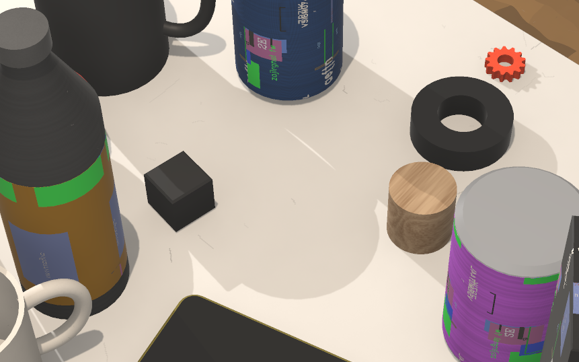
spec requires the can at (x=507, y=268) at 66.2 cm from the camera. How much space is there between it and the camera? About 72.9 cm.
